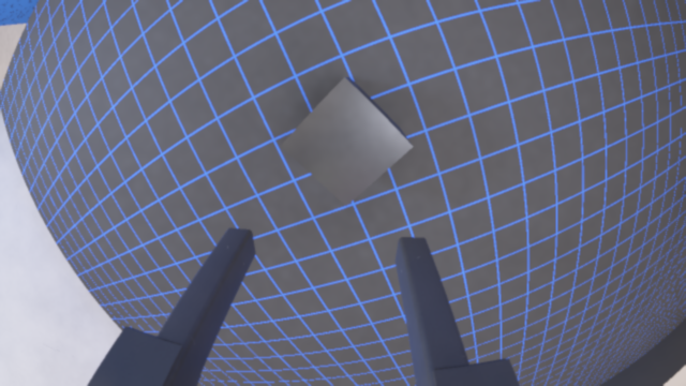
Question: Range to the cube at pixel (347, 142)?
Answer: ~13.4 cm

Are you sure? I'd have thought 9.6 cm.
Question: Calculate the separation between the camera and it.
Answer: ~13.4 cm

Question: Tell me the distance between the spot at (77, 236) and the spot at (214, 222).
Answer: ~26.2 cm

